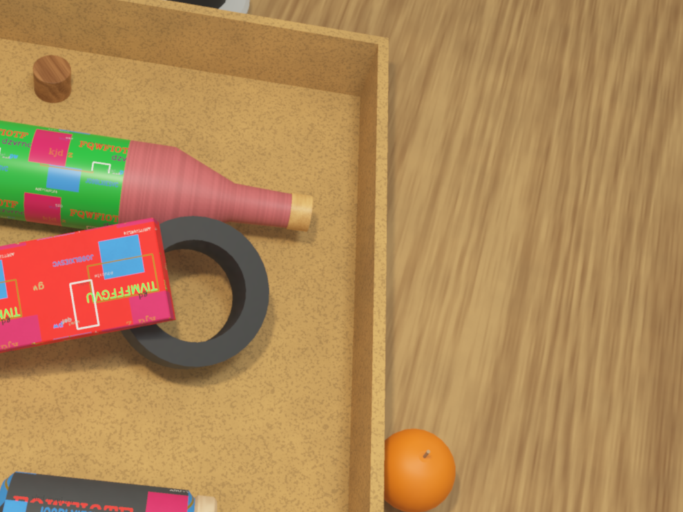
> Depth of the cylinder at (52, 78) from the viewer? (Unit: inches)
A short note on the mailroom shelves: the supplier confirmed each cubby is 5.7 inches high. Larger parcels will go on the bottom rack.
It's roughly 34.7 inches from the lens.
